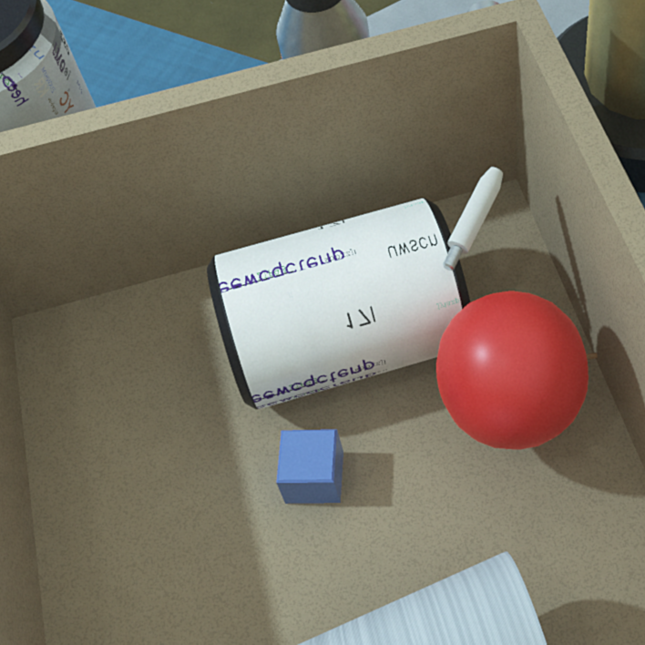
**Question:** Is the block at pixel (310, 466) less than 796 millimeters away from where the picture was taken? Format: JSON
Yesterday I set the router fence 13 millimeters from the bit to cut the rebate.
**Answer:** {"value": true}

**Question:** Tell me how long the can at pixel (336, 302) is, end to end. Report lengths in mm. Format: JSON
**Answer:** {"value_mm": 109}

